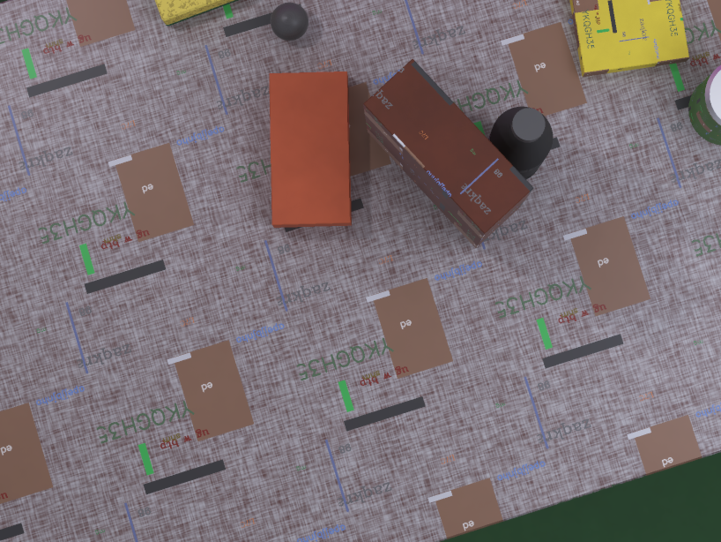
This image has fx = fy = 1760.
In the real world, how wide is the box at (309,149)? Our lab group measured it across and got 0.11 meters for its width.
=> 0.11 meters.
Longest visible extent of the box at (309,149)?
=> Around 0.22 meters.
